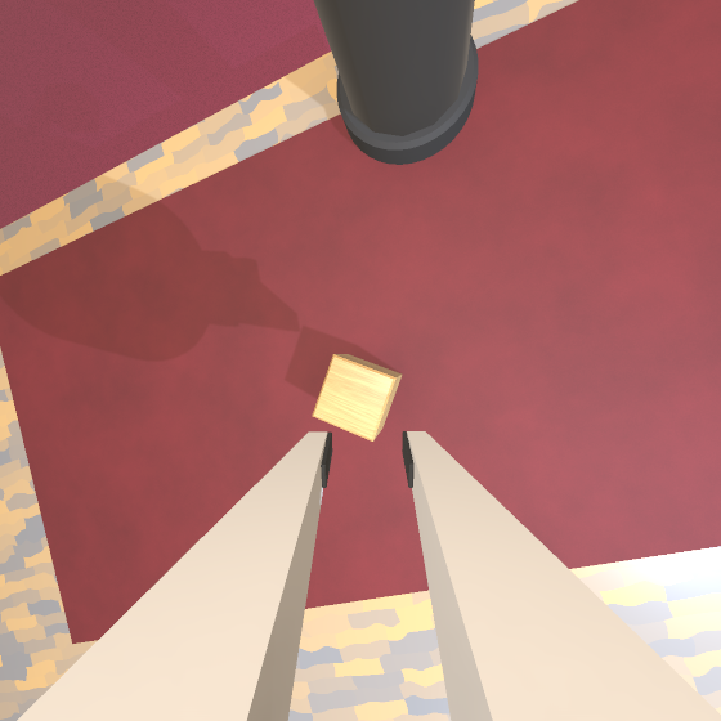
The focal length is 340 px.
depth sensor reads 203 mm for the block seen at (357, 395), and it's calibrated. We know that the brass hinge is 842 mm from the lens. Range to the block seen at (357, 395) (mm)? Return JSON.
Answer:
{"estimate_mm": 203}
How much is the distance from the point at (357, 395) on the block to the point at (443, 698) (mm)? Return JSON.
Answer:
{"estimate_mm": 223}
